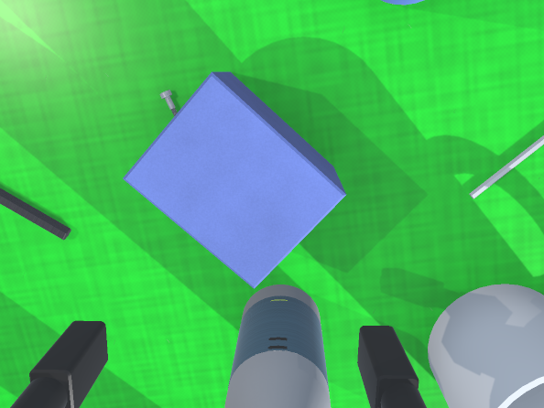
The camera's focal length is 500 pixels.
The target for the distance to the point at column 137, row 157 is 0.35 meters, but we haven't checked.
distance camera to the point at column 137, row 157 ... 0.27 meters
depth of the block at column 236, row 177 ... 0.2 meters
